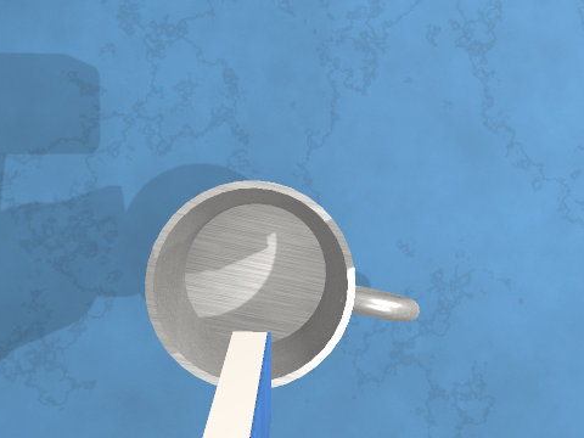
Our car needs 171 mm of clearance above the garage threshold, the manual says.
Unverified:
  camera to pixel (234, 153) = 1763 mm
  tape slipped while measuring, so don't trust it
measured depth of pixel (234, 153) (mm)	265
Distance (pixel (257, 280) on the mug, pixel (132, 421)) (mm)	98
